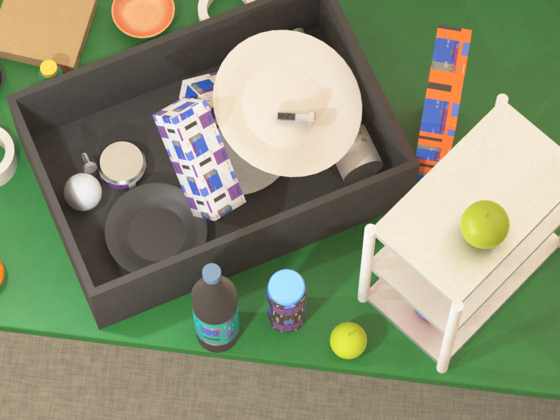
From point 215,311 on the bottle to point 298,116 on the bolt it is 0.4 meters.
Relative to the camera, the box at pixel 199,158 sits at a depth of 3.28 meters.
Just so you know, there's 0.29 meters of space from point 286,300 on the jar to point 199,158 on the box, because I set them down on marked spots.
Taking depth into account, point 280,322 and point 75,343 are 1.01 meters apart.
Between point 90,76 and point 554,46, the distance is 0.85 meters.
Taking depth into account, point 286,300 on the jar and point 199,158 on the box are 0.29 meters apart.
